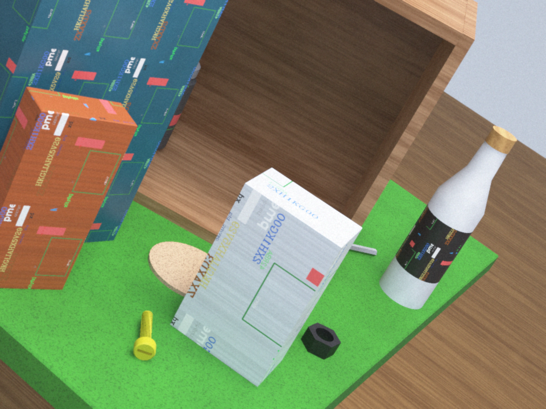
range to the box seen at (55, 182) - 77.8cm
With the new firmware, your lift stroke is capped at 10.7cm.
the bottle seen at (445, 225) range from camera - 108.9cm
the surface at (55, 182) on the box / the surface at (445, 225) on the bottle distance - 48.3cm
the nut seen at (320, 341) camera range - 95.2cm
